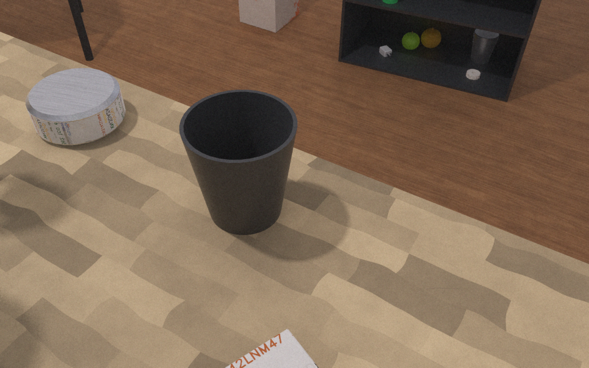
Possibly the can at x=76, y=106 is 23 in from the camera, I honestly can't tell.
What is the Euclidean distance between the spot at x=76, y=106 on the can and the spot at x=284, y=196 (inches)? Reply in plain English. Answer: Straight-line distance, the spot at x=76, y=106 on the can to the spot at x=284, y=196: 8.2 in.
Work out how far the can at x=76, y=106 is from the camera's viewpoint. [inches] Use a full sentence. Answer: The z-distance from the camera to the can at x=76, y=106 is 19.4 in.
